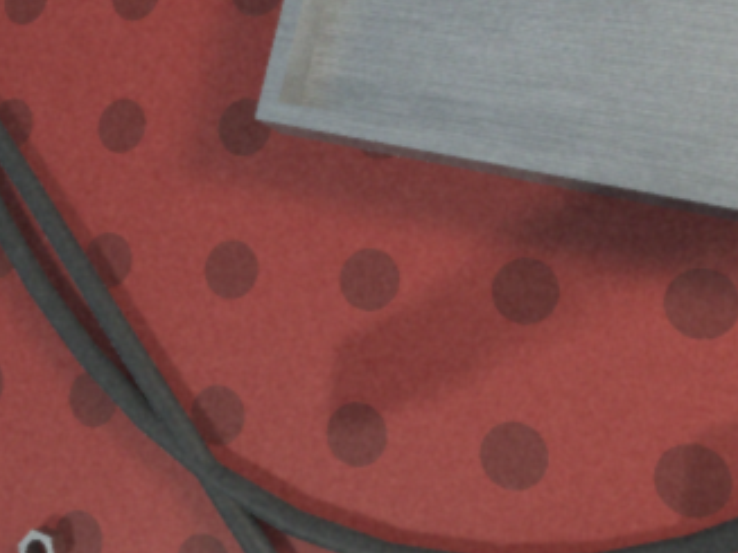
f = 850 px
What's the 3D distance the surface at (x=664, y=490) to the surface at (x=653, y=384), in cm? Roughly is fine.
Estimated: 2 centimeters.
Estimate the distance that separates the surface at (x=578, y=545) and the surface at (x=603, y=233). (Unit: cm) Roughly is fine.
About 6 centimeters apart.
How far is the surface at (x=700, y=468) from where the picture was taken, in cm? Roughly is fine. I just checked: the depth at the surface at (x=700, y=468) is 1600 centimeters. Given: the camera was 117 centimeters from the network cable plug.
About 17 centimeters, going by the photo. Is 1600 centimeters a typo?
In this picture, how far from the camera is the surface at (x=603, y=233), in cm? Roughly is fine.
It's 18 centimeters away.
